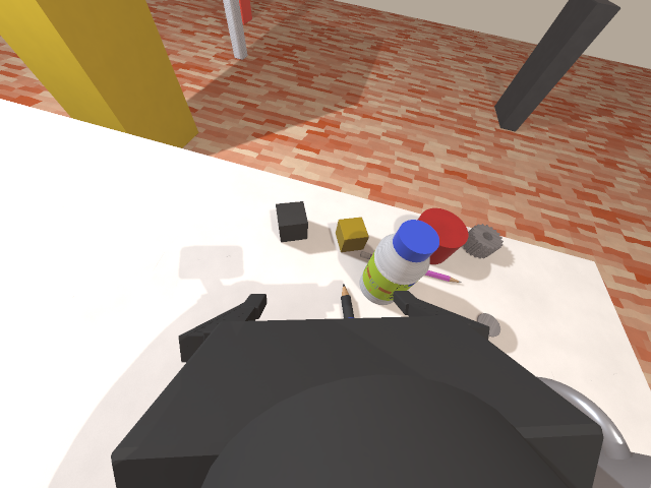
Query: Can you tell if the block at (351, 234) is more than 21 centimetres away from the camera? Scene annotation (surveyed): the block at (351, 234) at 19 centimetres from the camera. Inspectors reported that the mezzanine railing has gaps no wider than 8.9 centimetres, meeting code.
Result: no
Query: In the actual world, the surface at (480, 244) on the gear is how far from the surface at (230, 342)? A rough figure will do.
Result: 22 centimetres
